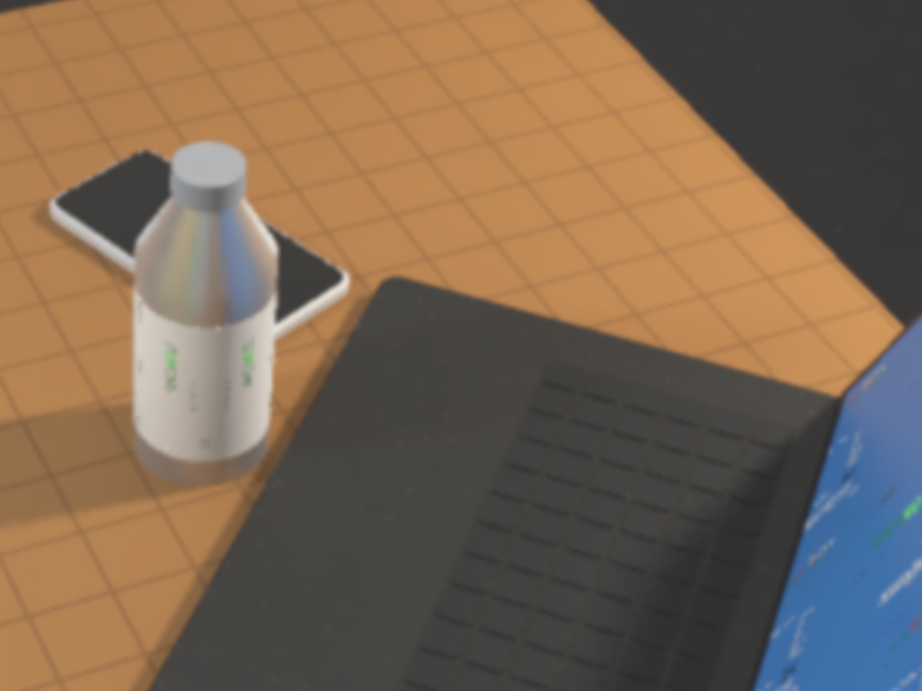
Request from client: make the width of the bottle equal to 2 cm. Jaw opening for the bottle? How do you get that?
Distance from the camera ~ 101.1 cm
Endpoints: (134, 313), (273, 313)
Size in the image = 273 - 134 = 139 px
Focal length ~ 2460 px
True size = distance from the camera * size in the image / focal length = 101.1 * 139 / 2460 = 5.7 cm
